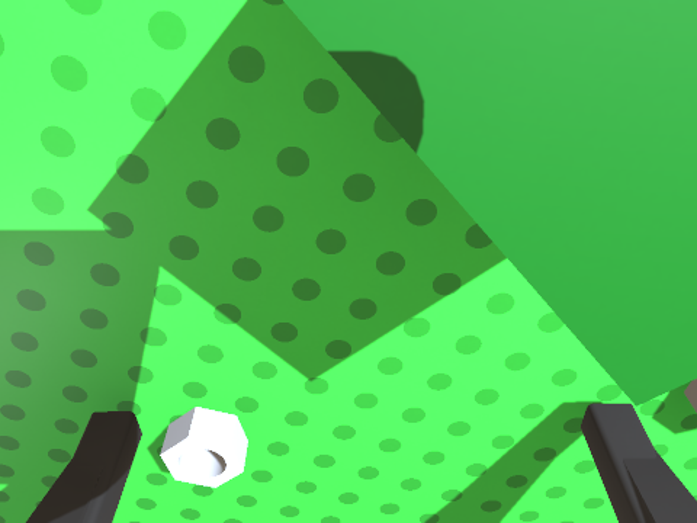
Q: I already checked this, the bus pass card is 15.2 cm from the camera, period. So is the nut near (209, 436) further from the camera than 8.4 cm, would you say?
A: Yes
